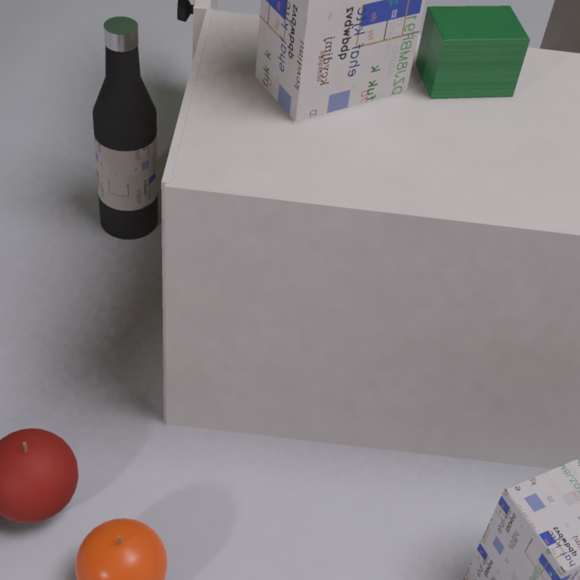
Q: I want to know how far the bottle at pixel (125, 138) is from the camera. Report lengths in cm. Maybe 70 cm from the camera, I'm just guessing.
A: 91.2 cm
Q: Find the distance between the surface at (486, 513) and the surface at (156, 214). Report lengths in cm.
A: 44.6 cm
